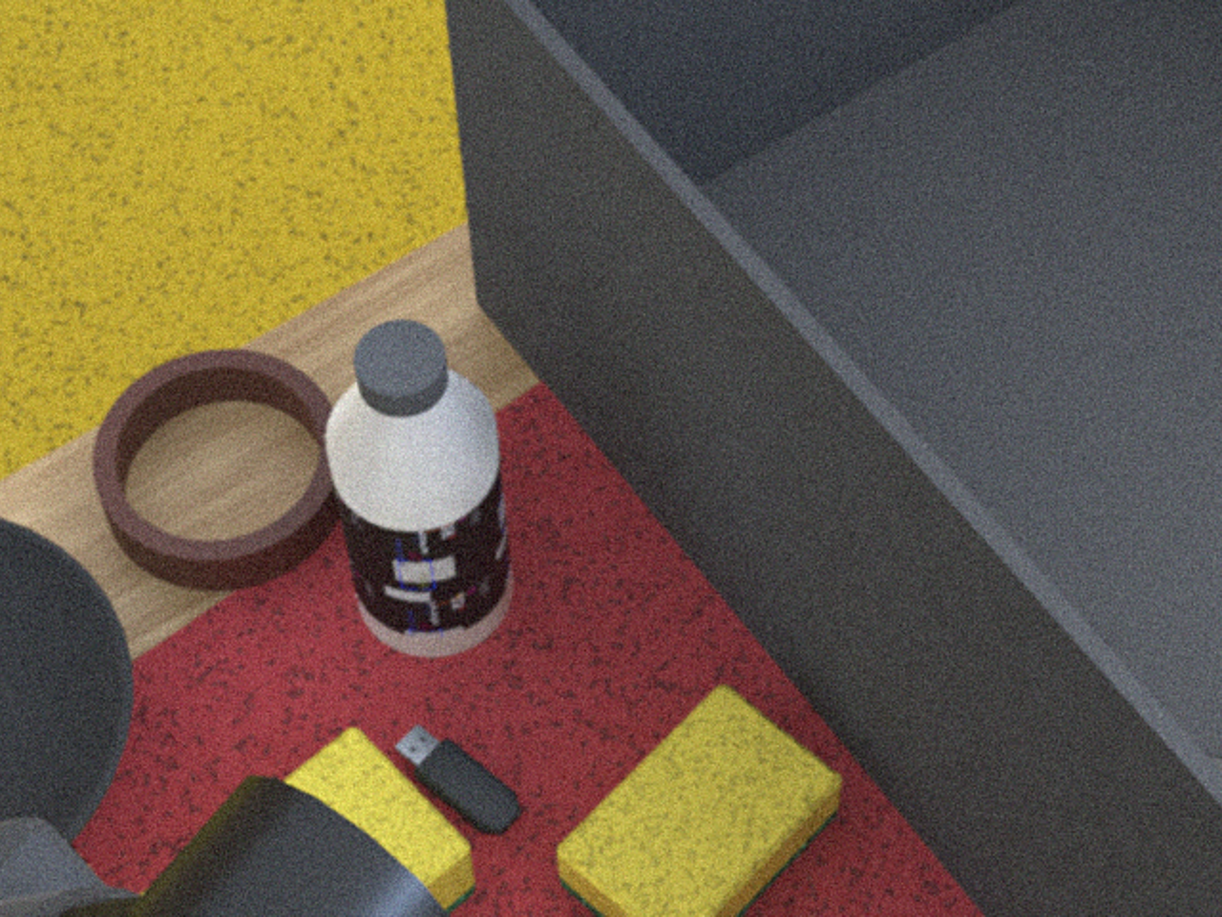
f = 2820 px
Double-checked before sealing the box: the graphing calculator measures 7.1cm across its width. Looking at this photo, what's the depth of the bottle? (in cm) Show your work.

Actual size ≈ 5.6 cm
Edge pixels: (337, 498), (501, 477)
Apparent size = √((501 - 337)² + (498 - 477)²) = 165 px
Distance = focal length × actual size / apparent size = 2820 × 5.6 / 165 = 95.7 cm
